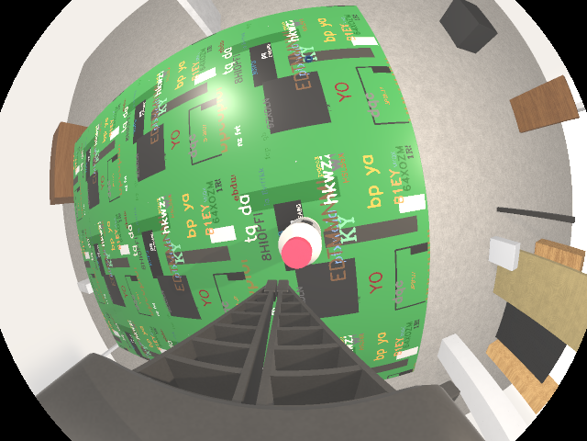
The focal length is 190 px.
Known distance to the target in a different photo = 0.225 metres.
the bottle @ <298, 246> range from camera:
0.187 metres.
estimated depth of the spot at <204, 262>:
0.33 metres.
